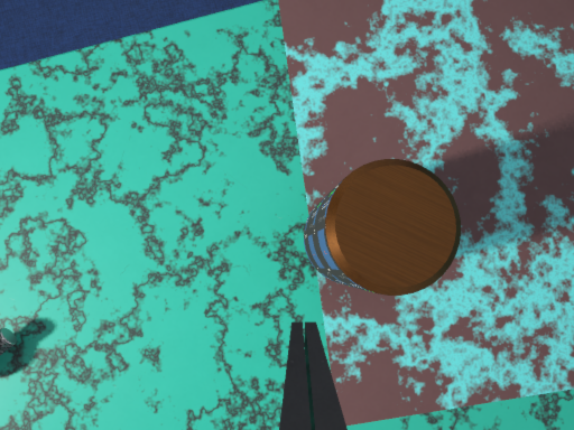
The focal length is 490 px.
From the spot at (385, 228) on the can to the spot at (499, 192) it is 174 millimetres.
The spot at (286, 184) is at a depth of 354 millimetres.
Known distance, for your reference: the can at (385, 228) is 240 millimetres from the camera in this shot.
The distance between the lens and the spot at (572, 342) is 369 millimetres.
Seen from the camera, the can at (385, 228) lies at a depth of 240 millimetres.
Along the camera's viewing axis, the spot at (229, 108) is 371 millimetres out.
